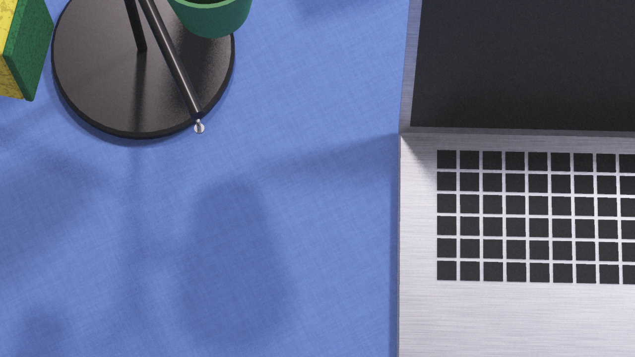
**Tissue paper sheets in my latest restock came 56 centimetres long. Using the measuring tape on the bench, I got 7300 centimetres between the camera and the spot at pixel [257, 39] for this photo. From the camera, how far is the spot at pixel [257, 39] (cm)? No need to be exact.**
That 7300 centimetres doesn't fit this picture. I'd estimate 141 centimetres.

